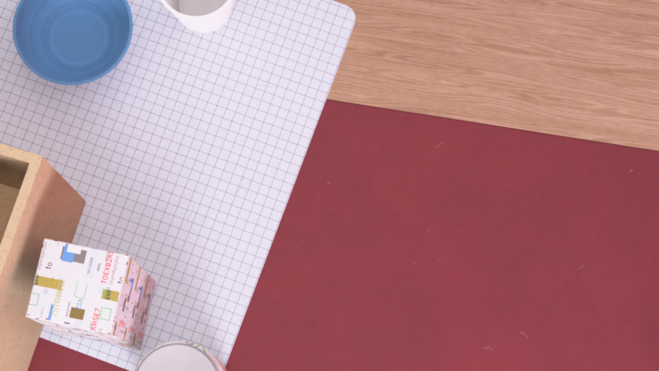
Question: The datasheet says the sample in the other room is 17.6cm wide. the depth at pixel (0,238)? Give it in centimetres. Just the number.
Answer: 140.1

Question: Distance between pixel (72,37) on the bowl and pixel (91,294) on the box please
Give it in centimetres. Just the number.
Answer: 34.2

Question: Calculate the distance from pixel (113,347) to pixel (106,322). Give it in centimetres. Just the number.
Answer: 19.8

